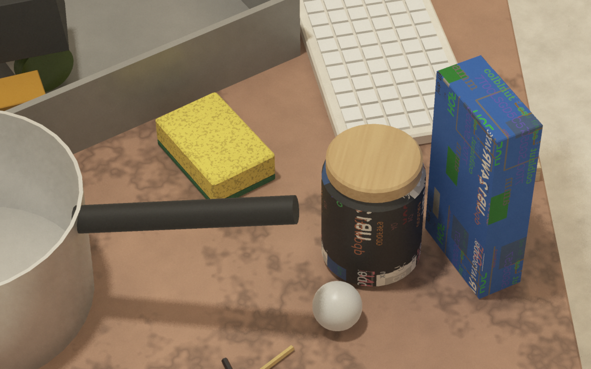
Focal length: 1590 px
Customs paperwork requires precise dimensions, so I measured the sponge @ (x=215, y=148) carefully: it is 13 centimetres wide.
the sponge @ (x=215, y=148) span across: 13 centimetres
